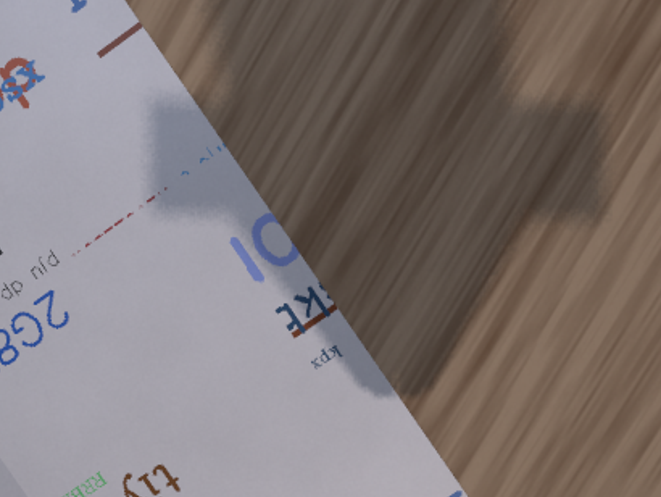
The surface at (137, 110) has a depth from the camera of 0.153 metres.
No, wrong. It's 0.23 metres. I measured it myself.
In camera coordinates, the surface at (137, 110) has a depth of 0.23 metres.
